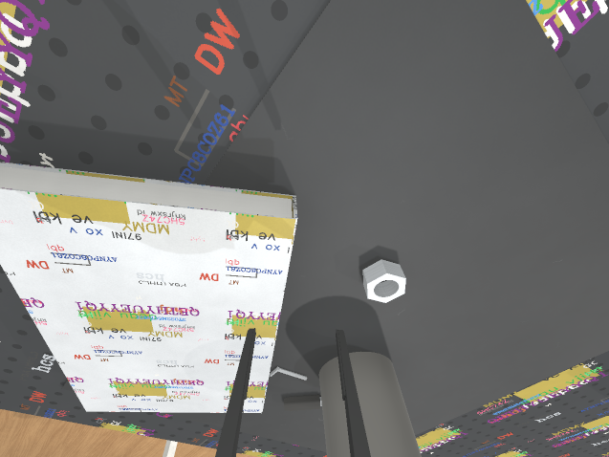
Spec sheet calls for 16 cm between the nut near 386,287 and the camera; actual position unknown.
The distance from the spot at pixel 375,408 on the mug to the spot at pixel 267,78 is 23.9 cm.
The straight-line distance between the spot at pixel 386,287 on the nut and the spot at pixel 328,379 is 11.3 cm.
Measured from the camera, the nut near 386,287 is 21.1 cm away.
